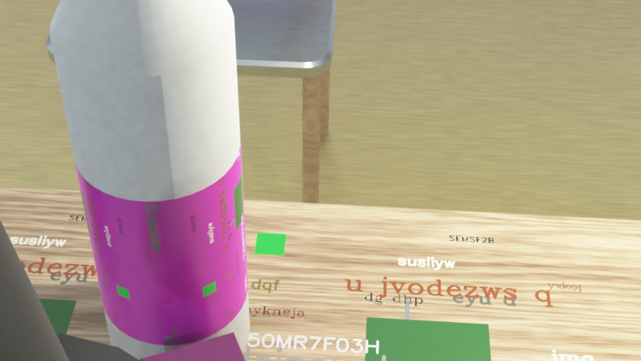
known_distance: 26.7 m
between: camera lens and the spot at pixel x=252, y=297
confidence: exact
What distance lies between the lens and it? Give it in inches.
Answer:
That 26.7 m doesn't fit this picture. I'd estimate 26.7 inches.
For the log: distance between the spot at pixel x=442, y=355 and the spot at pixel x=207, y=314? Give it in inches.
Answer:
6.1 inches
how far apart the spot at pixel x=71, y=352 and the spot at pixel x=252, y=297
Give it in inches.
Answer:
11.9 inches
